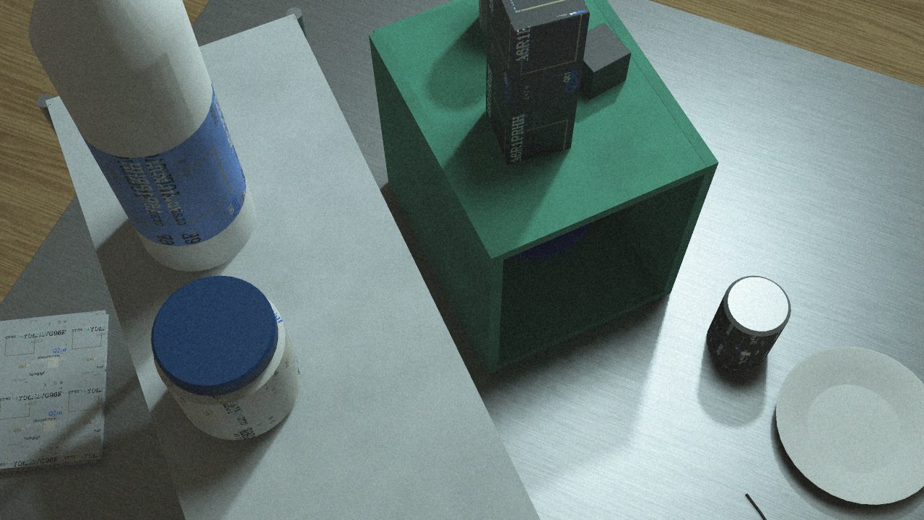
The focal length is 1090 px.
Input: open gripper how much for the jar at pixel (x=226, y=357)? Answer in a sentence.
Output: It measures about 8 cm.
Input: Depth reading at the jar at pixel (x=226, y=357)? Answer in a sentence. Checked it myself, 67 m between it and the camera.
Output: About 67 cm, going by the photo. Is 67 m a typo?
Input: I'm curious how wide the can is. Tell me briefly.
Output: 7 cm wide.
